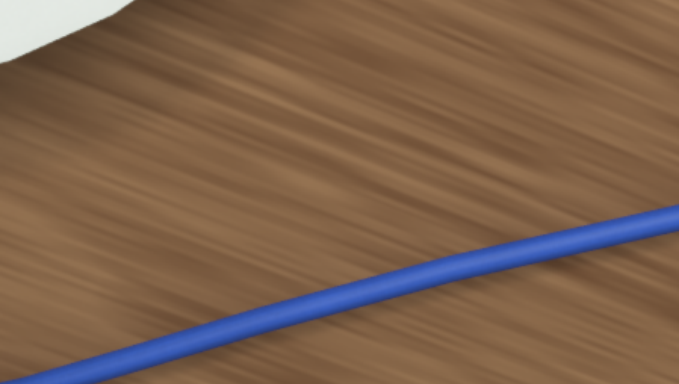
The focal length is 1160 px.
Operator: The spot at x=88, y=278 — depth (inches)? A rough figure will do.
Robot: 8
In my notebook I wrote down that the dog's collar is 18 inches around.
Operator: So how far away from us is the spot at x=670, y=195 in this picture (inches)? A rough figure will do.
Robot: 8
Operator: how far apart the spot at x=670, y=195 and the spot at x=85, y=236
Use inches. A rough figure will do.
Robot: 4
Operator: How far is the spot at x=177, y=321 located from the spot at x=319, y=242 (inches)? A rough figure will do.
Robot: 1
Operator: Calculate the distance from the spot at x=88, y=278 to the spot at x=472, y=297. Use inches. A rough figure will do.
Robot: 3
